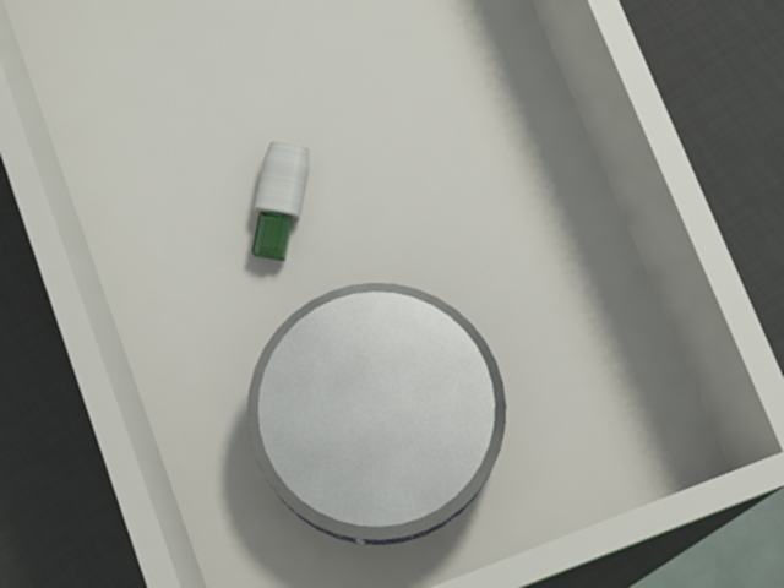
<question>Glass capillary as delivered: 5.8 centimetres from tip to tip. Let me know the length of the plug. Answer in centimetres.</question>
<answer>I make the plug about 4.2 centimeters.</answer>
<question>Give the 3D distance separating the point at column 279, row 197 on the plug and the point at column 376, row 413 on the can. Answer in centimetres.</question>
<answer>Roughly 8.9 centimeters in a straight line.</answer>
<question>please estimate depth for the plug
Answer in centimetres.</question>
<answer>Estimated at 55.2 centimeters.</answer>
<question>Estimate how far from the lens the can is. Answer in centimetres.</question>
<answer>The can sits about 51.4 centimeters away.</answer>
